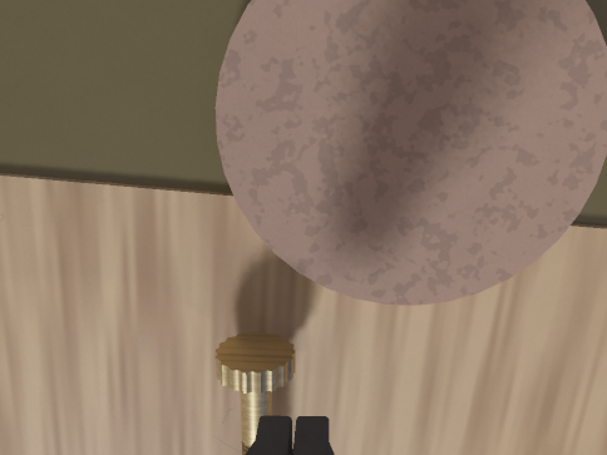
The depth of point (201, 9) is 0.15 m.
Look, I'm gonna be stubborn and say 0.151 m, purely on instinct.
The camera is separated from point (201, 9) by 0.15 m.
